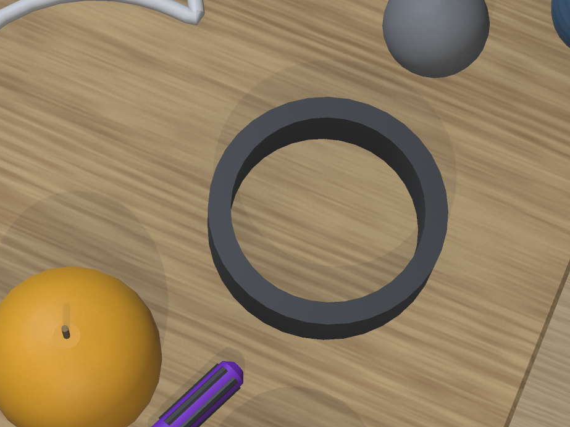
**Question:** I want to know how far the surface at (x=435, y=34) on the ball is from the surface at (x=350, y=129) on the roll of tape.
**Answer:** 5.1 centimeters.

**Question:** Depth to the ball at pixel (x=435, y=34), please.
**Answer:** 69.3 centimeters.

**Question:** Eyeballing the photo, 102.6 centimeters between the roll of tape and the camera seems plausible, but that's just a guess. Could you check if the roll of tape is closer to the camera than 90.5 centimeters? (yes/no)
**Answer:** Yes.

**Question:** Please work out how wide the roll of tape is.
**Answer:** 9.3 centimeters.

